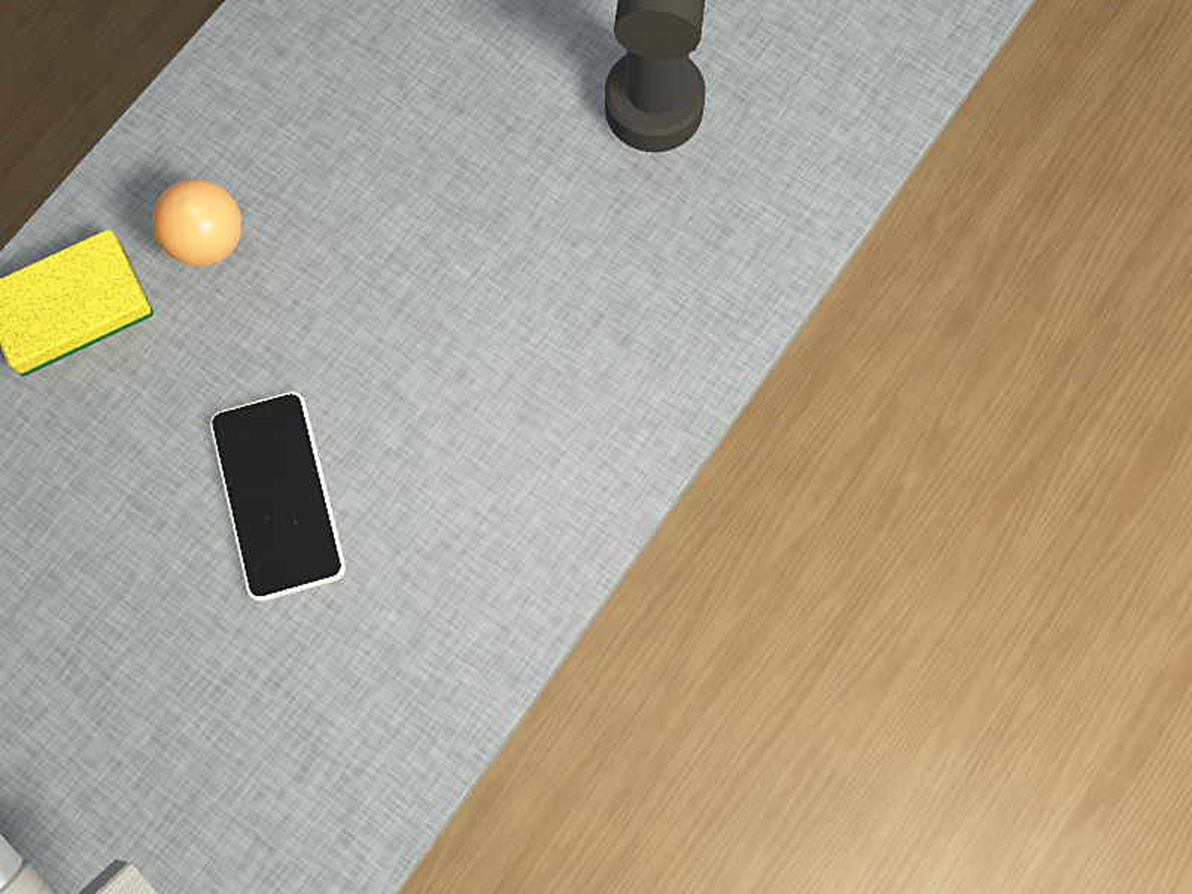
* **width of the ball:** 2.5 inches.
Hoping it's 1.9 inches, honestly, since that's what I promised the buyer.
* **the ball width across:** 2.5 inches.
